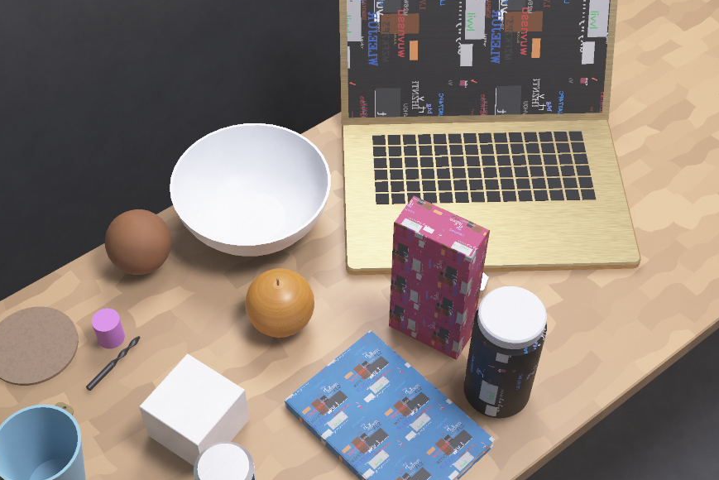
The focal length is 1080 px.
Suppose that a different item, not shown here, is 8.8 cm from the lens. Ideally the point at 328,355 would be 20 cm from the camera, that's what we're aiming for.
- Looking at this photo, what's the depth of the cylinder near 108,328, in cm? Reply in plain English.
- That's 114.7 cm.
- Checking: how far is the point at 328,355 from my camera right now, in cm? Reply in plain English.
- It's about 116.9 cm away.
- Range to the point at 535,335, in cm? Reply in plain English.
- The point at 535,335 sits about 101 cm away.
